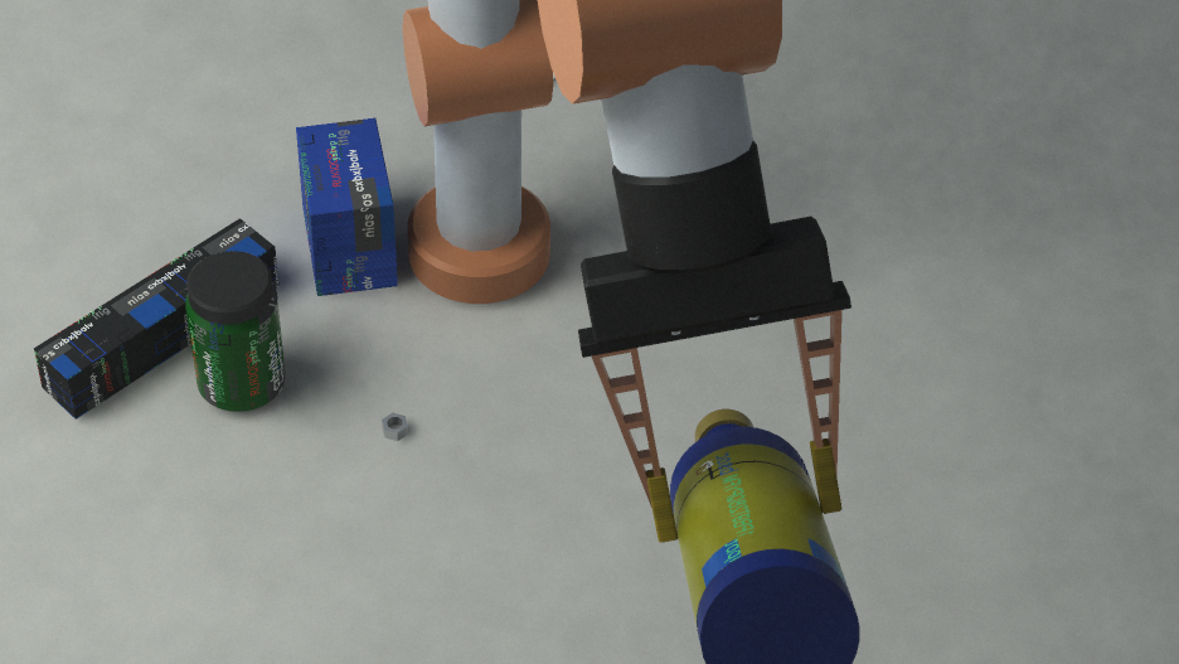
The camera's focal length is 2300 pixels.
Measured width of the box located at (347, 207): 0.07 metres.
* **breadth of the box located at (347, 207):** 0.07 metres.
